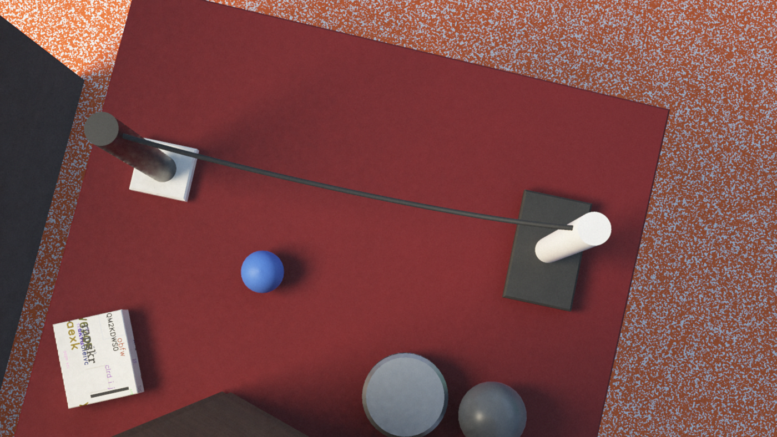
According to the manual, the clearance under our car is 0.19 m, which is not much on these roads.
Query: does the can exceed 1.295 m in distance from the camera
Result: nope
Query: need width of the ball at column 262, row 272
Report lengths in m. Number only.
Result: 0.042
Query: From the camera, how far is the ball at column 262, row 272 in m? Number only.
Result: 1.082
